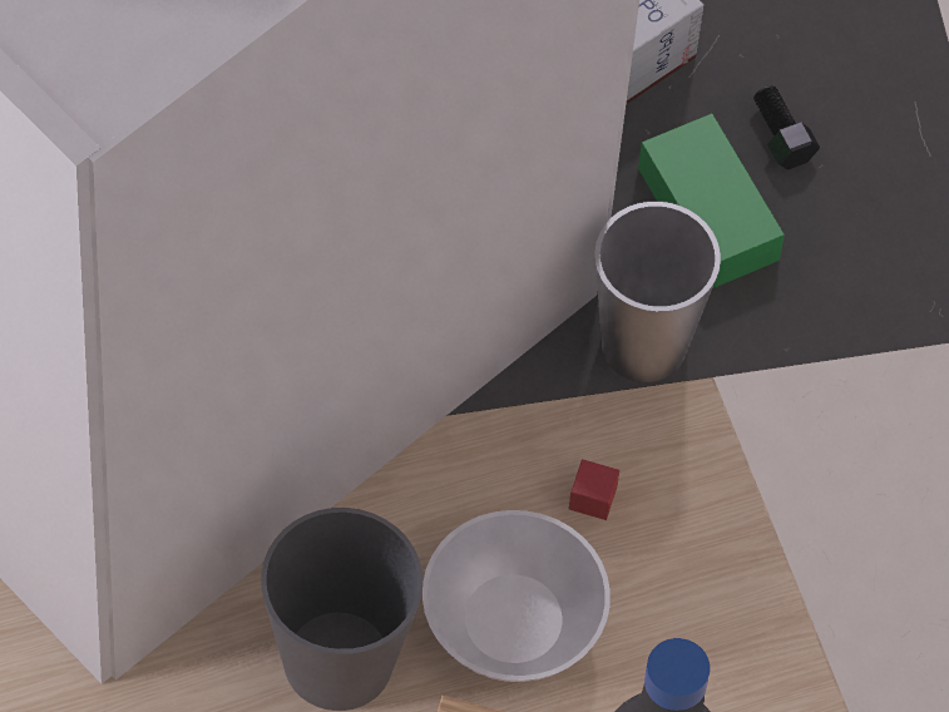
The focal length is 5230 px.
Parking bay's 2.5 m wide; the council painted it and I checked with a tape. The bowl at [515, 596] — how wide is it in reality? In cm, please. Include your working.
Depth: about 299.9 cm
Endpoints: (423, 596), (609, 596)
Span in pixels = 609 - 423 = 186 px
Physical span = depth * span in pixels / focal length = 299.9 * 186 / 5230 = 10.7 cm
